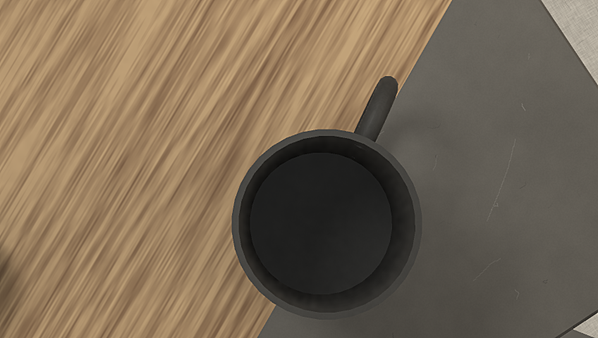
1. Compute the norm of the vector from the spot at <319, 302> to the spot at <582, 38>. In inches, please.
about 43.6 in
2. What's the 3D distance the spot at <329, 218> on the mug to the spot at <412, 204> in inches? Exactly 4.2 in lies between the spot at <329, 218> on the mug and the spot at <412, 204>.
4.2 in
